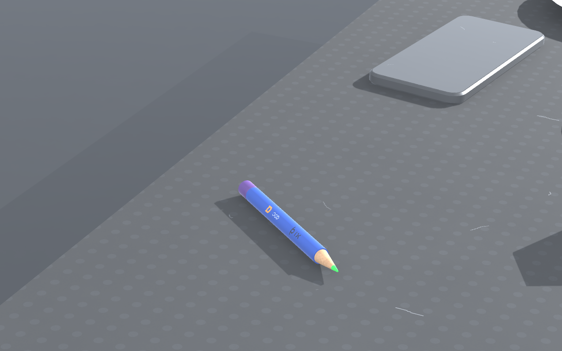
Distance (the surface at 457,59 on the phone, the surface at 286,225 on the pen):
10.9 inches
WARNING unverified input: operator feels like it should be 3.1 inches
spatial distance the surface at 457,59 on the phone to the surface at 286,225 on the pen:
10.9 inches
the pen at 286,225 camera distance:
29 inches
